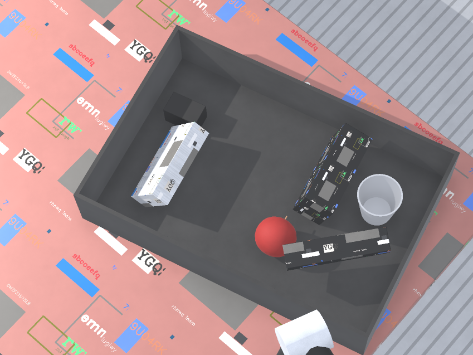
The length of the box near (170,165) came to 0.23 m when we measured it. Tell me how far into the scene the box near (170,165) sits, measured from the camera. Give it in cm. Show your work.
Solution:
Real size = 23.0 cm (from the question)
Endpoints: (145, 206), (195, 122)
Size in the image = √((195 - 145)² + (206 - 122)²) = 98 px
Focal length ≈ 1230 px
Depth = focal length · real size / size in the image = 1230 · 23.0 / 98 = 288.7 cm
